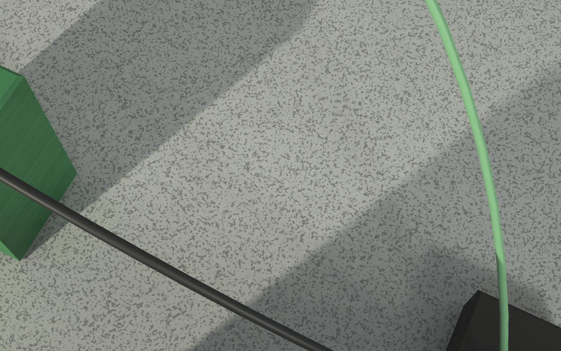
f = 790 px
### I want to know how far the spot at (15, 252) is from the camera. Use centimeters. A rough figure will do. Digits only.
47

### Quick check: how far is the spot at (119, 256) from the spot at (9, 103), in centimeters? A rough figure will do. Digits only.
13

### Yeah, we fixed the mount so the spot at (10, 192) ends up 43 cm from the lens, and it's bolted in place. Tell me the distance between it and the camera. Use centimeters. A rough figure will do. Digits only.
43

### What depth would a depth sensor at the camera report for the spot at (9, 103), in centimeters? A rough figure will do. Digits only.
39

